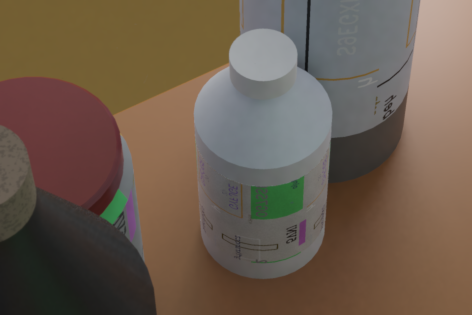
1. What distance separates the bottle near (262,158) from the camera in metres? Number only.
0.639
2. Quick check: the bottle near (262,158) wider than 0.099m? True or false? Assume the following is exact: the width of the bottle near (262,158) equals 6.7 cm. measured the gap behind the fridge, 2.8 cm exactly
false
